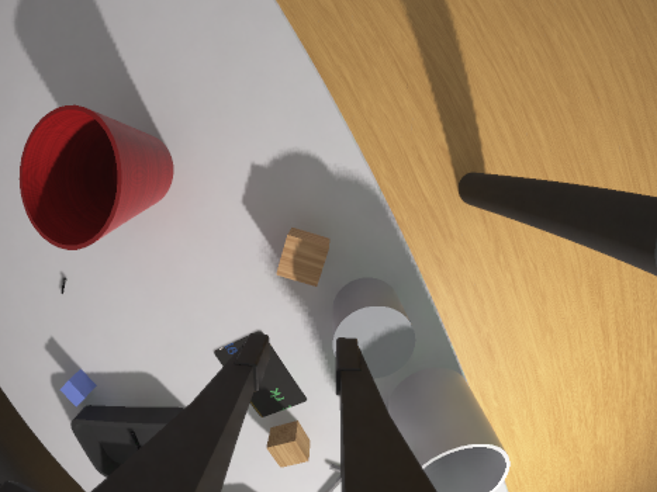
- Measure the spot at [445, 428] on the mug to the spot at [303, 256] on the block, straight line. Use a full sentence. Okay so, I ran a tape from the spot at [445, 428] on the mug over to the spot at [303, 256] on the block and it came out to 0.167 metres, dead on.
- From the spot at [445, 428] on the mug to the spot at [303, 256] on the block it is 0.167 metres.
